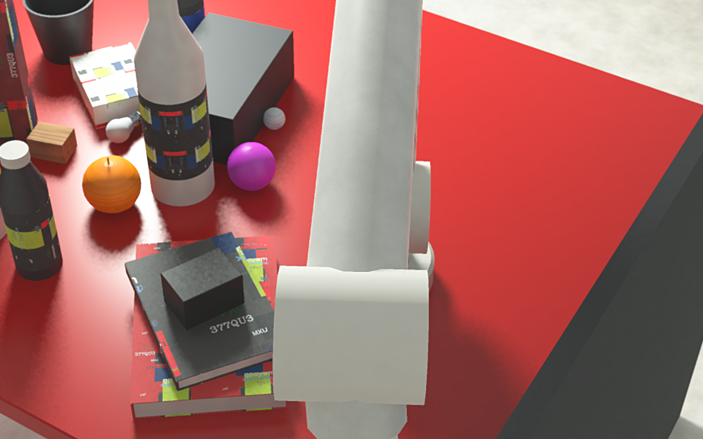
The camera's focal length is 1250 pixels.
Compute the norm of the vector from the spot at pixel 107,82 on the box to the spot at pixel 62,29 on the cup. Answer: 4 inches
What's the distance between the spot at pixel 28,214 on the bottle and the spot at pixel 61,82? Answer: 14.6 inches
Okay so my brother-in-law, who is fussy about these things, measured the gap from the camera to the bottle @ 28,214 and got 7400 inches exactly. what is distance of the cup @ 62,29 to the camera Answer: 63.3 inches
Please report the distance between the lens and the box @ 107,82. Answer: 61.9 inches
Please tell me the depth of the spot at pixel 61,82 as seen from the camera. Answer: 64.2 inches
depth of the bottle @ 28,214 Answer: 7400 inches can't be right. It looks like about 51.4 inches.
